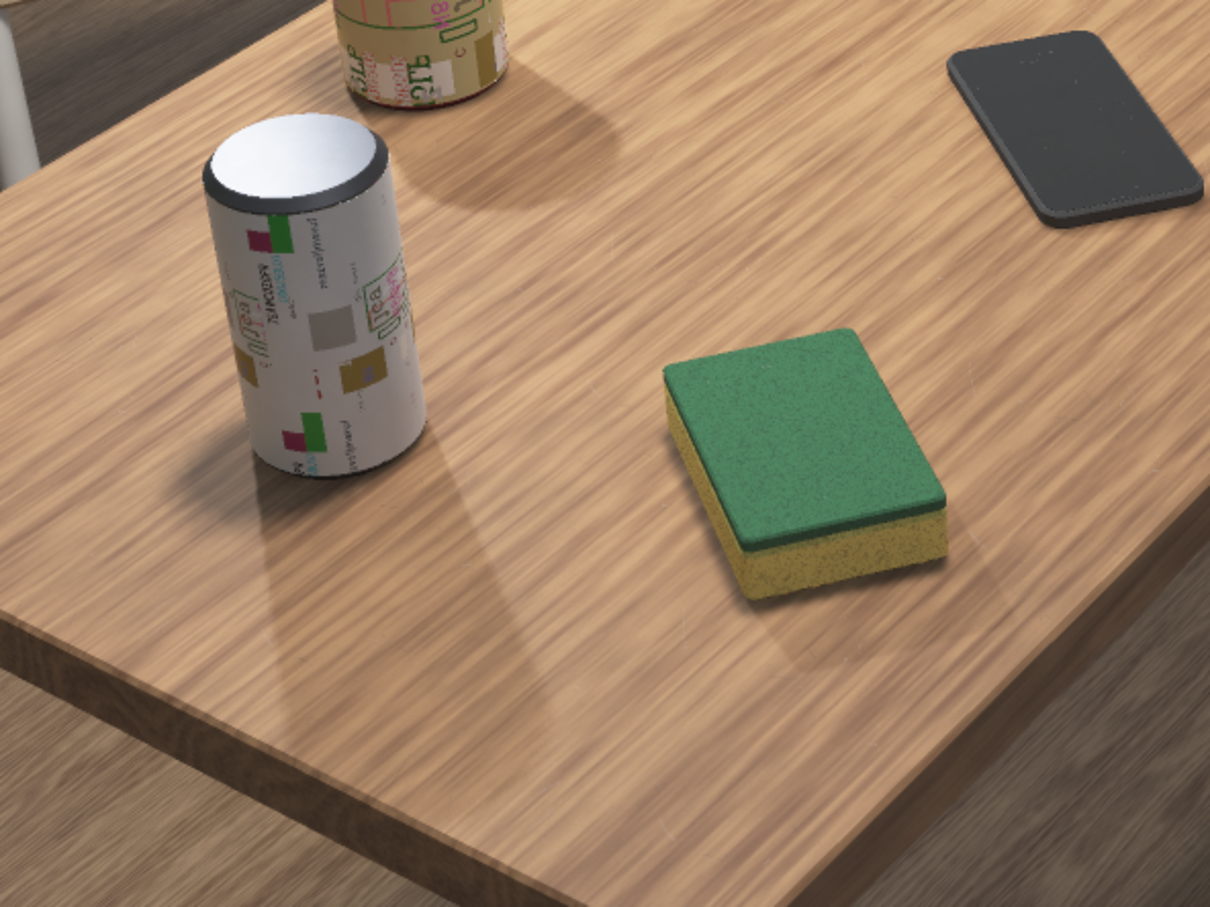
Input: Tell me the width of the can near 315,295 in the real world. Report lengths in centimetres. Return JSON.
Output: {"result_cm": 6.4}
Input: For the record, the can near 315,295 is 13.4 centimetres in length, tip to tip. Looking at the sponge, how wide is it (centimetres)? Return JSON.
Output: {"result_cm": 7.9}
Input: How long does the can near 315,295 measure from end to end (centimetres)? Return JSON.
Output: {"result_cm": 13.4}
